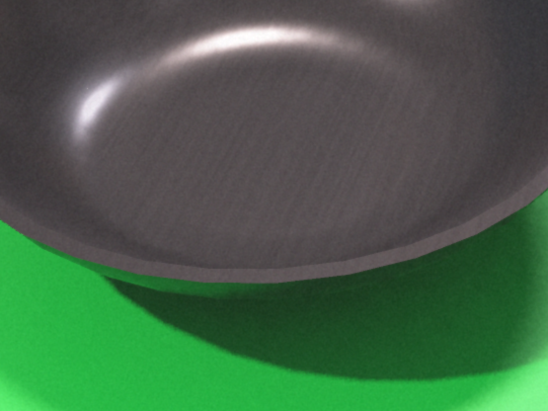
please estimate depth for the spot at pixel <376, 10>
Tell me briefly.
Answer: The spot at pixel <376, 10> is at a depth of 30.9 cm.
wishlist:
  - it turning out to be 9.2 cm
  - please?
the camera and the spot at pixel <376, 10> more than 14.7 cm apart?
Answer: Yes.
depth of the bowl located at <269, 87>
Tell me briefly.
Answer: The camera sees the bowl located at <269, 87> at a depth of 30 cm.
